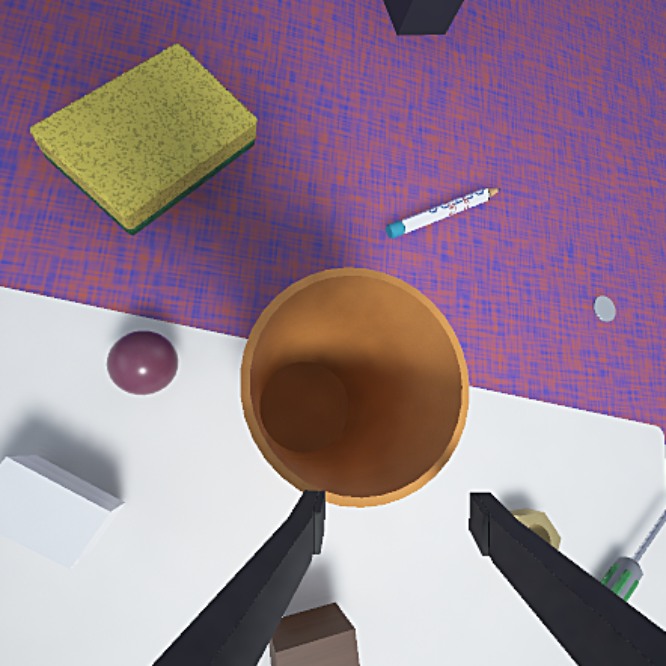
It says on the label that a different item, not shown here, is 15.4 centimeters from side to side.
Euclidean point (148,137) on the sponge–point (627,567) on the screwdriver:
38.2 centimeters
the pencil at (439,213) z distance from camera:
29.7 centimeters
